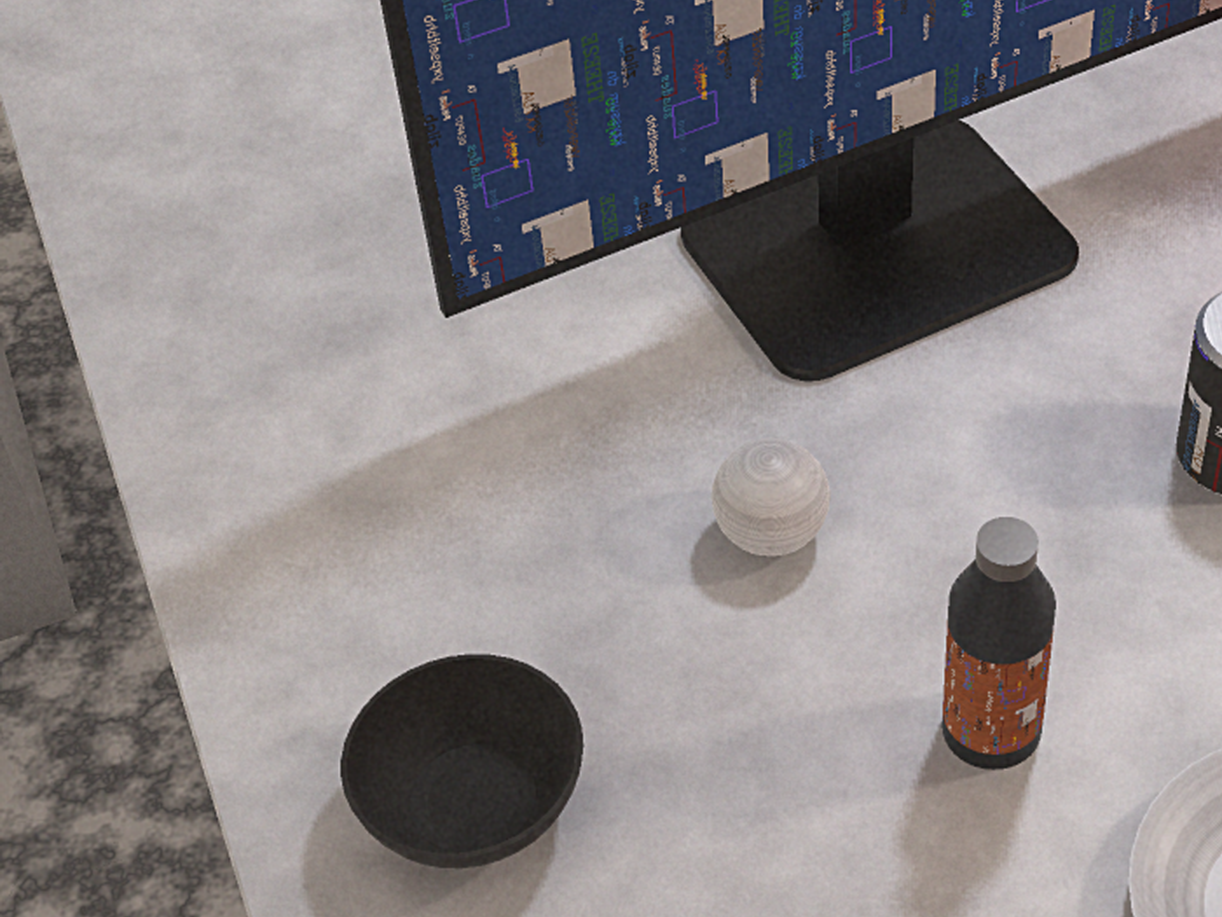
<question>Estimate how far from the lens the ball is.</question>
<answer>1226 millimetres.</answer>
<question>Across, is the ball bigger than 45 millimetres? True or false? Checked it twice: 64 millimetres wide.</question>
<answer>True.</answer>
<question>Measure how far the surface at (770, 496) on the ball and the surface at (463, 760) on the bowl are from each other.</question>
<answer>216 millimetres.</answer>
